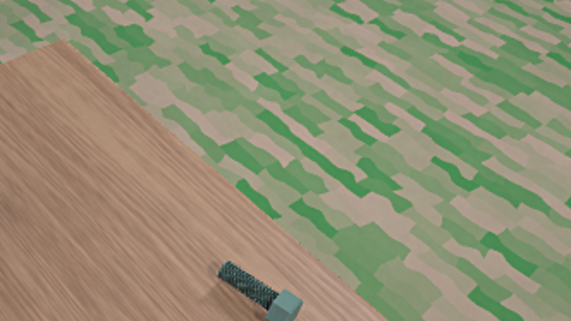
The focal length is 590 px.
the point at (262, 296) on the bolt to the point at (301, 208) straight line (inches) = 48.2
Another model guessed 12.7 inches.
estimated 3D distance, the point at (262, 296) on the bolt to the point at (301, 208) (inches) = 48.2
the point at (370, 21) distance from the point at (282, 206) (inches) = 36
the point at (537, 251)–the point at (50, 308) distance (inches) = 56.2
